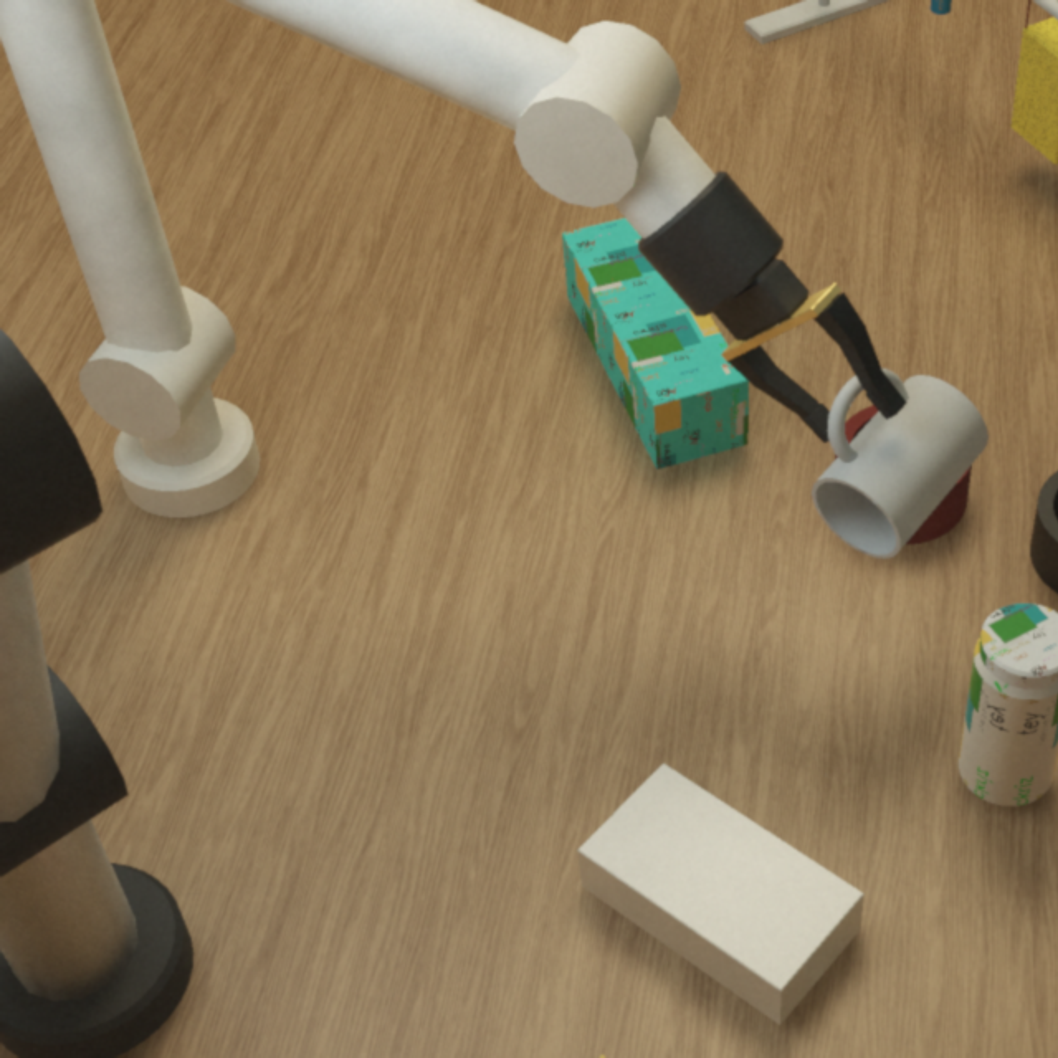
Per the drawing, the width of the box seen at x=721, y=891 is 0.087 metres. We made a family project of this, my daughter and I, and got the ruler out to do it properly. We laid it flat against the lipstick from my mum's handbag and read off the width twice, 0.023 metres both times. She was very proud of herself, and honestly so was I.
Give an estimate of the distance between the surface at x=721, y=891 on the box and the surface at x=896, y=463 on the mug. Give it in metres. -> about 0.271 metres
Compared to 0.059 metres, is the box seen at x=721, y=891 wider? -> yes
